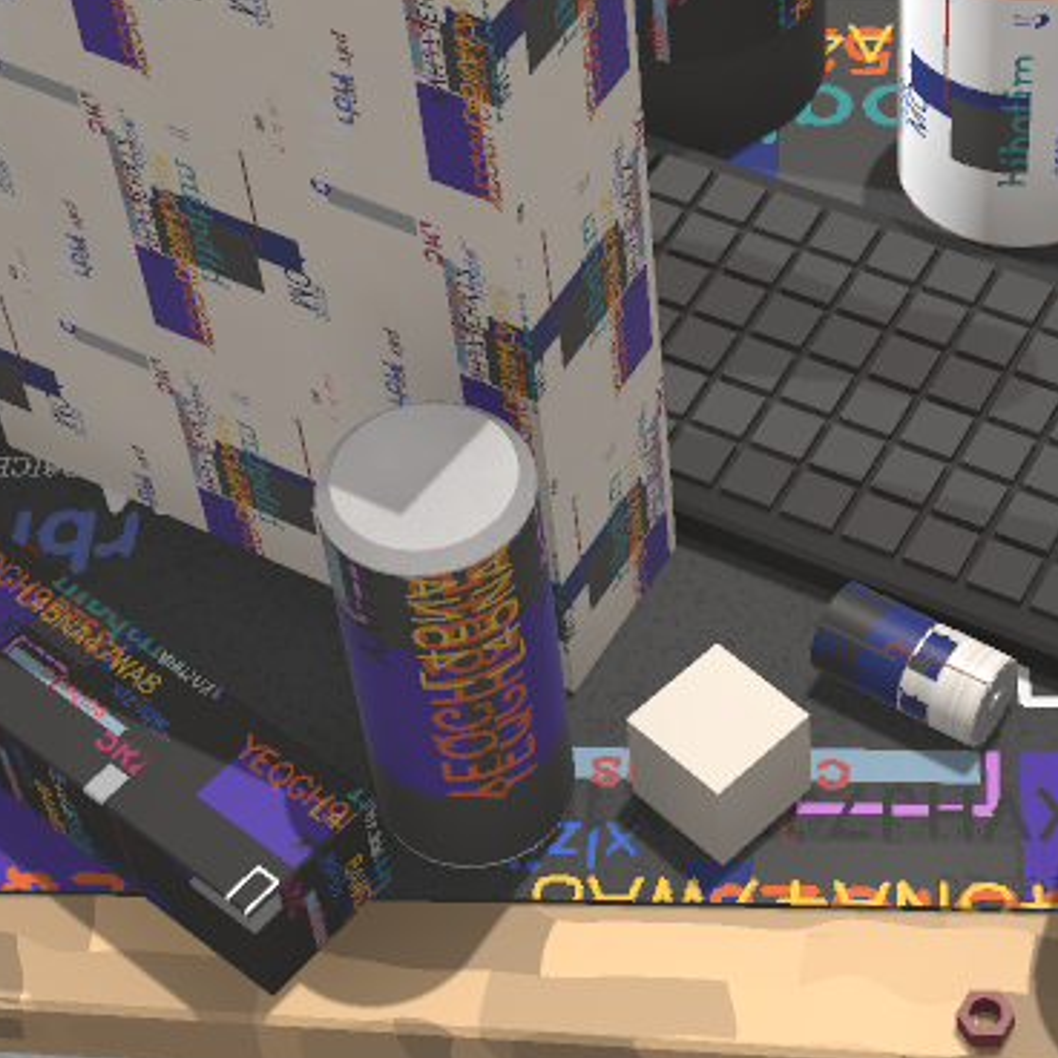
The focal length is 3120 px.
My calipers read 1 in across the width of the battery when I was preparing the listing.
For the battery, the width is 1 in.
